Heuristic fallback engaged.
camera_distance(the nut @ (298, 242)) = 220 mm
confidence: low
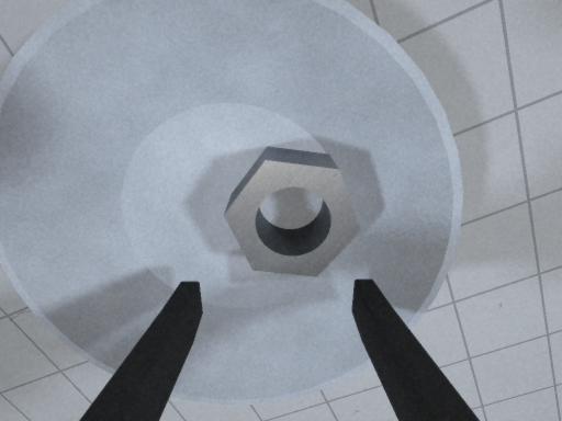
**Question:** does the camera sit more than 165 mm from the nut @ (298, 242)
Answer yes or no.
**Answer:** no

